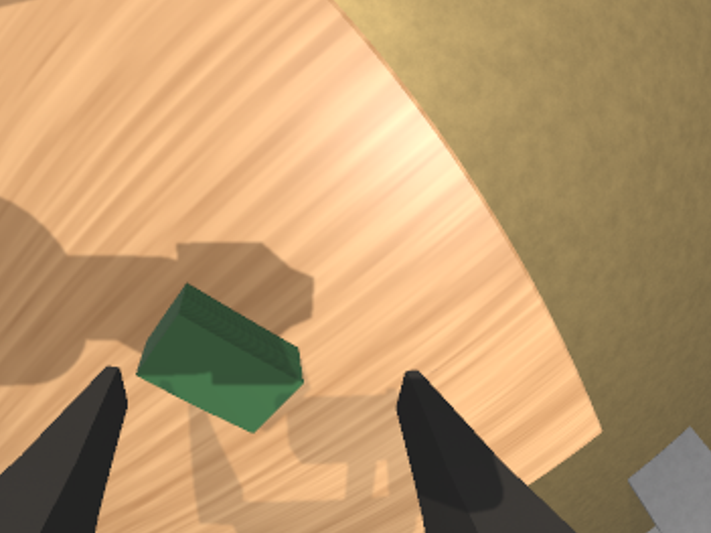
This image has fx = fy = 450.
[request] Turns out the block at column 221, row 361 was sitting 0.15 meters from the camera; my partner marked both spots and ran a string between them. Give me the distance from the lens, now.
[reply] 0.15 meters.
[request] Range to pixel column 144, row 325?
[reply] 0.162 meters.
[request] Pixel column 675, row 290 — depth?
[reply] 1.543 meters.
